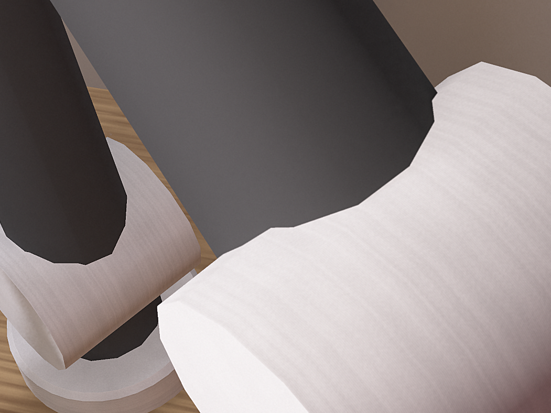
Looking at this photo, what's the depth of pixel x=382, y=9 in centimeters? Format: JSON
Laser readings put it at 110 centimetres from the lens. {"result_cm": 110}
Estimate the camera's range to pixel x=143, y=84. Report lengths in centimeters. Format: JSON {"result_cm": 45.7}
